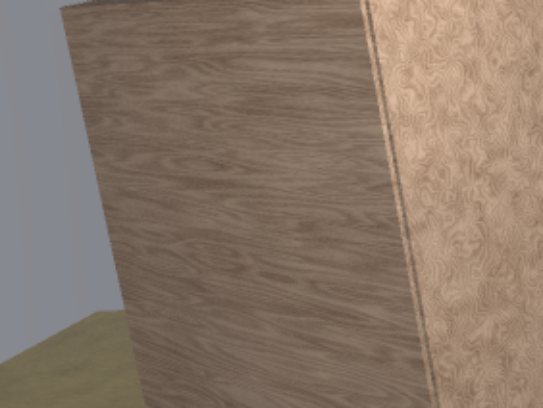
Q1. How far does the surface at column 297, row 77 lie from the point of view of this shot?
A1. 109.3 cm

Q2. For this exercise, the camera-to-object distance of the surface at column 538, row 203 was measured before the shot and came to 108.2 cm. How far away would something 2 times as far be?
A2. 216.4 cm

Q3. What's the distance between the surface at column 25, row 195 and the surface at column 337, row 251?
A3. 339.2 cm

